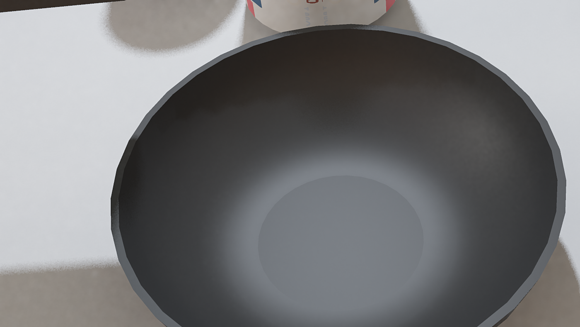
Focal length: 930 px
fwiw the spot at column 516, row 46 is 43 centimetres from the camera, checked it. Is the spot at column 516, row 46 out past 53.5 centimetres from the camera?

nope

